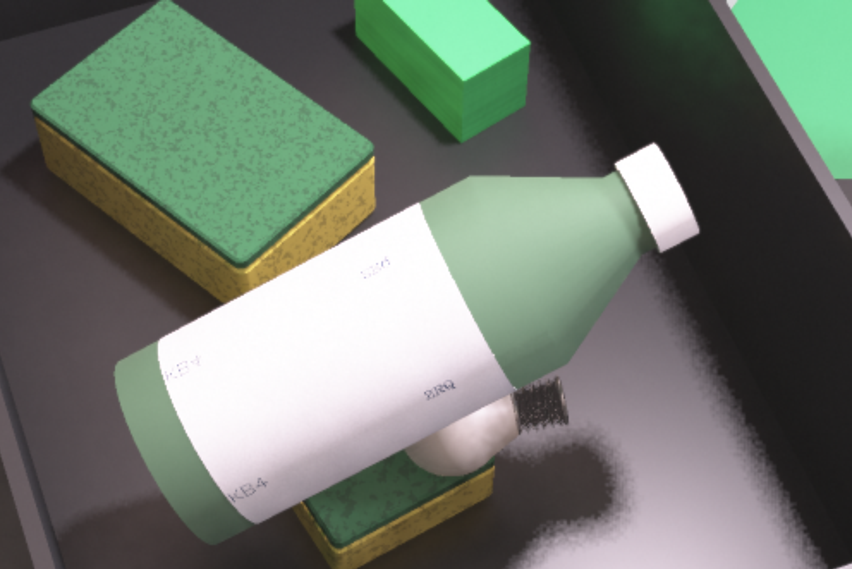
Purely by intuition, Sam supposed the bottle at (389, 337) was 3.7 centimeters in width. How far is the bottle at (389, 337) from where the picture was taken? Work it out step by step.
Actual size ≈ 6.3 cm
Endpoints: (364, 231), (461, 419)
Size in pixels = sqrt((461 - 364)^2 + (419 - 231)^2) = 212 px
Focal length ≈ 1850 px
Depth = focal length * actual size / size in pixels = 1850 * 6.3 / 212 = 55.0 cm
